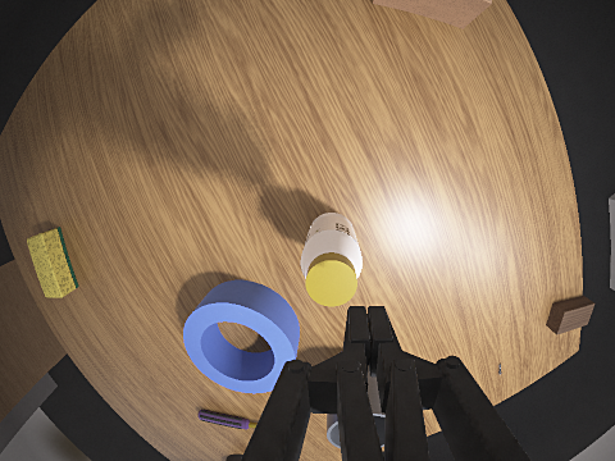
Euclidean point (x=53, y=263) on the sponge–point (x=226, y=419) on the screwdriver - 0.324 m
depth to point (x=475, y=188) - 0.233 m
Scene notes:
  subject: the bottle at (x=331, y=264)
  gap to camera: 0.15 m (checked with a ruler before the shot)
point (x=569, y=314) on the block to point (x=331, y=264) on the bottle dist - 0.328 m
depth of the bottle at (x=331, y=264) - 0.15 m
